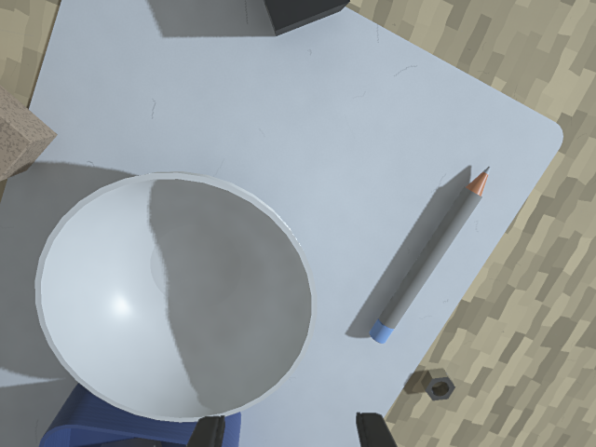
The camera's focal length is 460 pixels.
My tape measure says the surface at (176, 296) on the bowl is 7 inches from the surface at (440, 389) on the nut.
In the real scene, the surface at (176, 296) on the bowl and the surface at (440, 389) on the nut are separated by 7 inches, point to point.
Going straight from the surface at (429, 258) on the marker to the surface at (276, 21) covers 6 inches.
